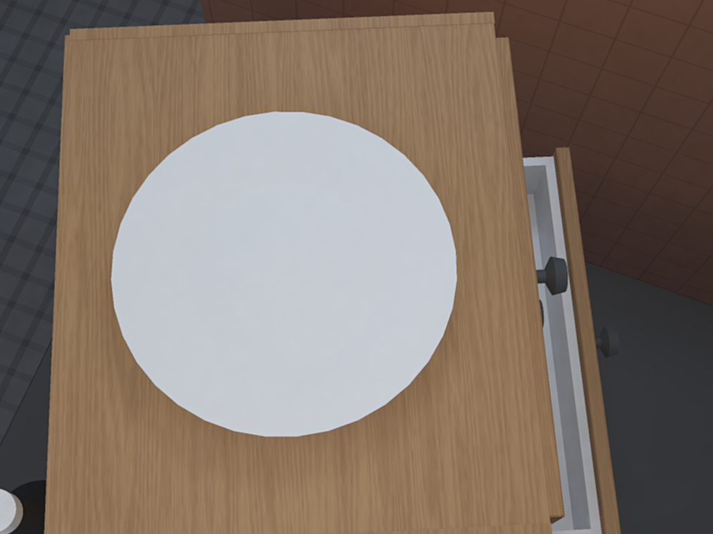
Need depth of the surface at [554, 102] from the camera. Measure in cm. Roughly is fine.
About 113 centimetres.
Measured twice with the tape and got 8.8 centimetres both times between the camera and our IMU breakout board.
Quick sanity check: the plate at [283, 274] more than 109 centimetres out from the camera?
No.
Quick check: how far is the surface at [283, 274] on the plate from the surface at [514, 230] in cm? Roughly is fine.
About 16 centimetres.
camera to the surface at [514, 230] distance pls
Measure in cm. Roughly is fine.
About 72 centimetres.
